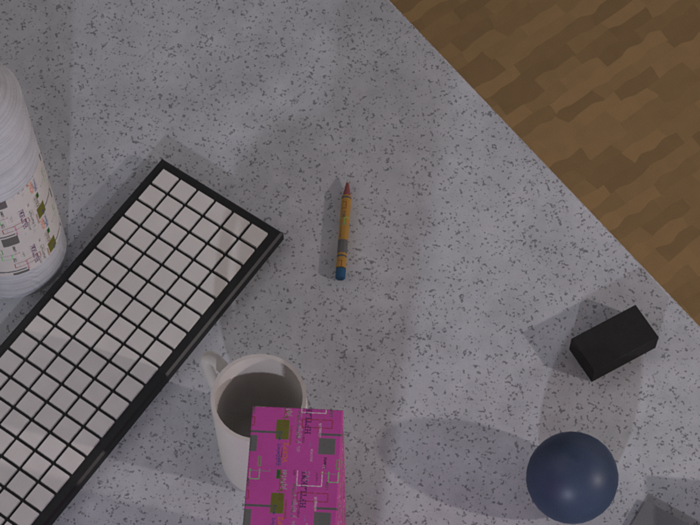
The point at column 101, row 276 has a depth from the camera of 1.5m.
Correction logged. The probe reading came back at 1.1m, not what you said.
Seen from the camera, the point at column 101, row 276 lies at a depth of 1.1m.
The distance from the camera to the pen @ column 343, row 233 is 1.1m.
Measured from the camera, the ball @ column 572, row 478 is 1m away.
